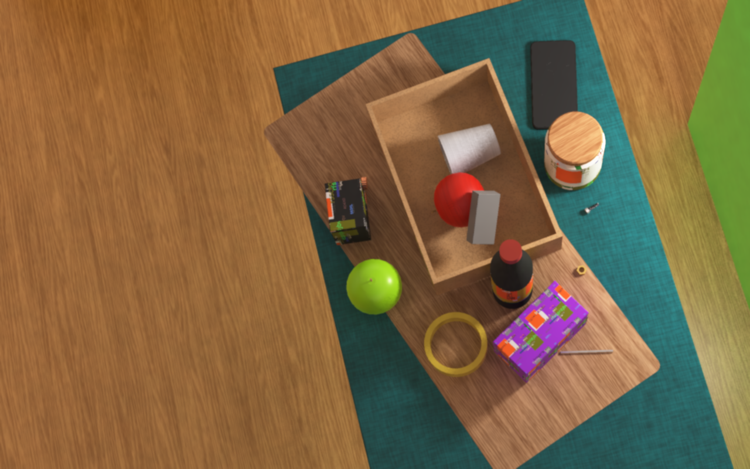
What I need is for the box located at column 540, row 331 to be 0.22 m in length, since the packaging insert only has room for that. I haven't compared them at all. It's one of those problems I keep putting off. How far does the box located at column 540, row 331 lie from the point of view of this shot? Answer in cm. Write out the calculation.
Physical size ~ 13.3 cm
Edges: (507, 364), (573, 298)
Apparent size = sqrt((573 - 507)**2 + (364 - 298)**2) = 93 px
Focal length ~ 1370 px
Depth = focal length * physical size / apparent size = 1370 * 13.3 / 93 = 195.9 cm
